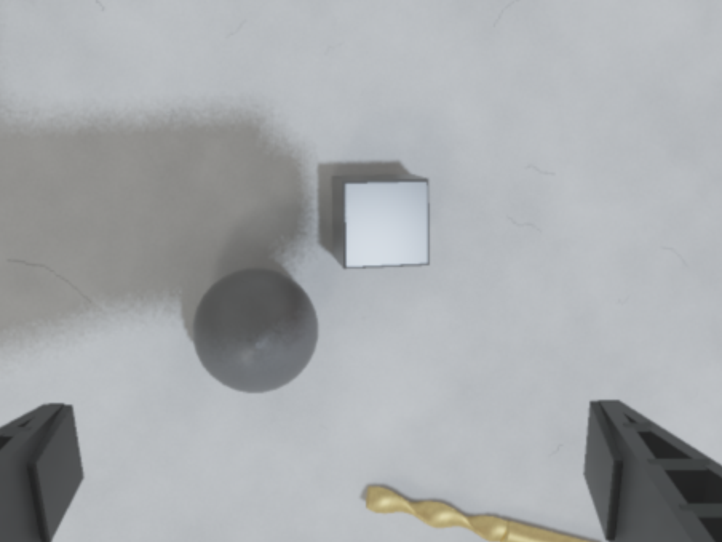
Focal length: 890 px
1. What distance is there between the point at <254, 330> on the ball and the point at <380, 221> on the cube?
~0.056 metres
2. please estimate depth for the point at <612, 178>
0.341 metres or so.
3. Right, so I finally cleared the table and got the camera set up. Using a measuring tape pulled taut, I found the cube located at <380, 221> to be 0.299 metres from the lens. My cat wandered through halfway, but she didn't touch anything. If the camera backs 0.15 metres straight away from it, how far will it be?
That would be 0.449 metres.
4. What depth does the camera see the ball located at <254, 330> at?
Depth: 0.286 metres.
